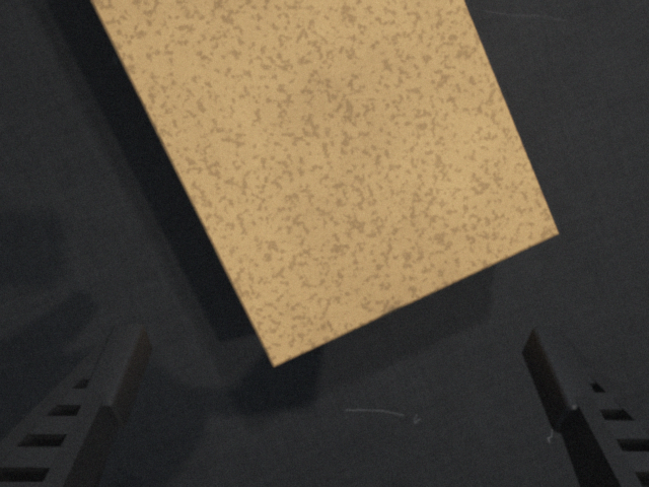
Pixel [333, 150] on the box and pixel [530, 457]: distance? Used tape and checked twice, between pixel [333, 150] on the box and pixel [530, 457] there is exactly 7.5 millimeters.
I think there's been a mix-up: it looks like 154 millimeters, not 7.5 millimeters.
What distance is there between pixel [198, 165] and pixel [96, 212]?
66 millimeters
